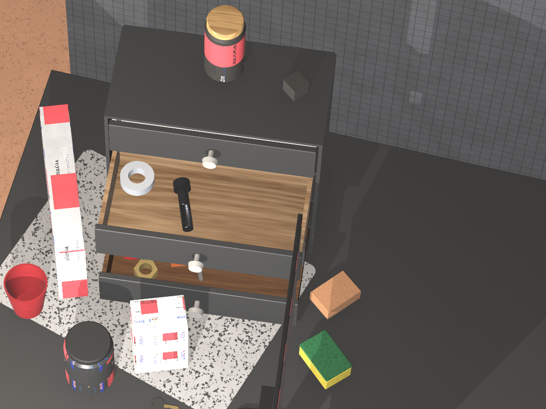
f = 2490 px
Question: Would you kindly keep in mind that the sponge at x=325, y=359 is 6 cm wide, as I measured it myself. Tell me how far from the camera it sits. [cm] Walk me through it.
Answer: Real span ~ 6.0 cm (your figure)
Endpoints: (311, 369), (339, 348)
Apparent span = sqrt((339 - 311)**2 + (369 - 348)**2) = 35 px
Depth = focal length * real span / apparent span = 2490 * 6.0 / 35 = 426.9 cm
